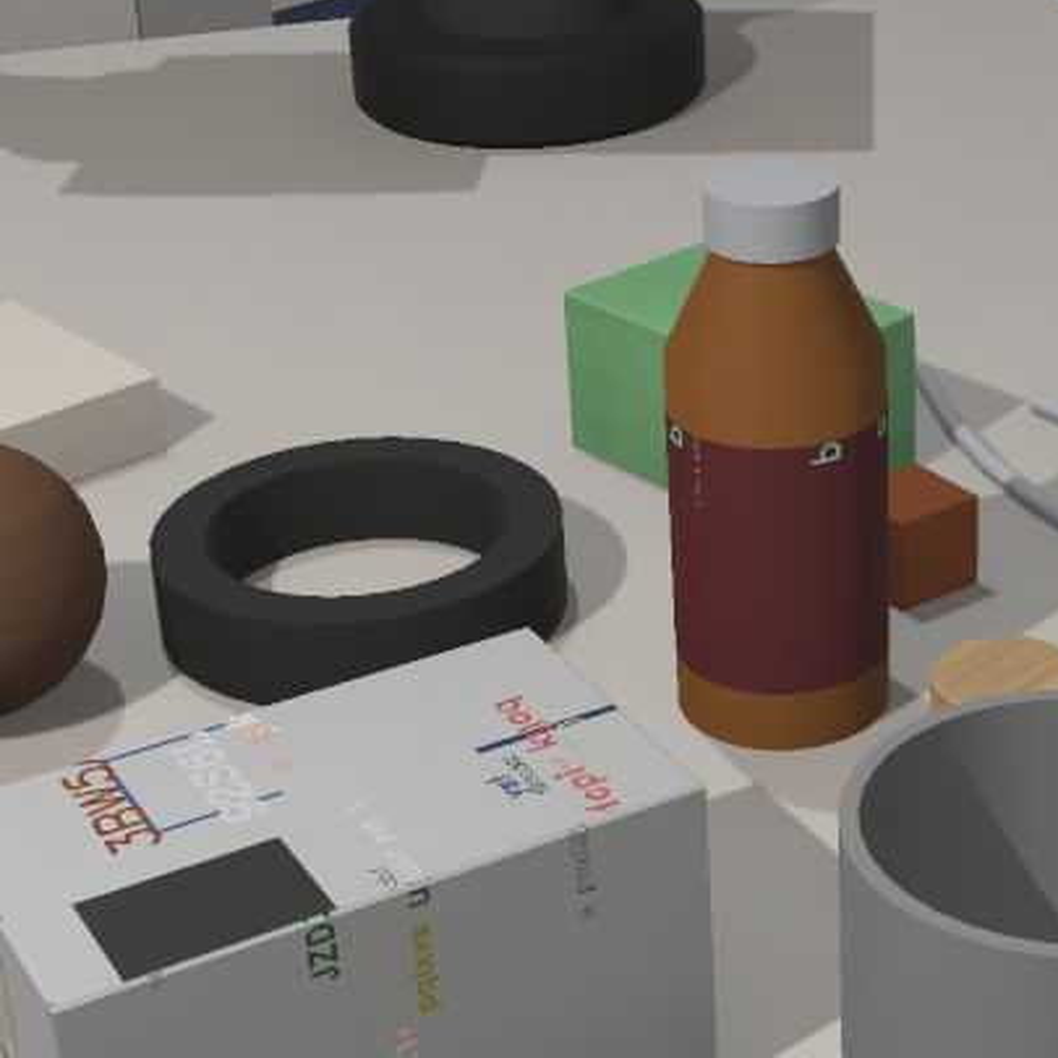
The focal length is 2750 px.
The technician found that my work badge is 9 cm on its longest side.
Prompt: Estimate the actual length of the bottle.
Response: 13.5 cm

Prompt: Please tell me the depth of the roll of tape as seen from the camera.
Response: 72.7 cm

